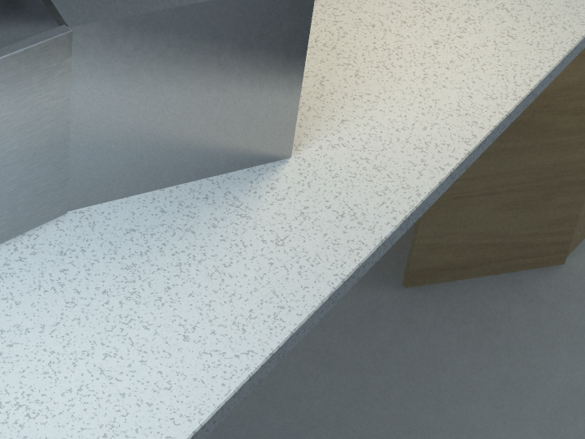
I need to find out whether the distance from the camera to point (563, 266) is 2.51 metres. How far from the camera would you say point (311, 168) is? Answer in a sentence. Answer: The range from the camera to point (311, 168) is 1.86 metres.
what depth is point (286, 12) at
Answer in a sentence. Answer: Seen from the camera, point (286, 12) lies at a depth of 1.71 metres.
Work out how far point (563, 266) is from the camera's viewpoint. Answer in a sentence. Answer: Seen from the camera, point (563, 266) lies at a depth of 3.02 metres.
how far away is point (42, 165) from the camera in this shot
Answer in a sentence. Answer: The z-distance from the camera to point (42, 165) is 1.67 metres.
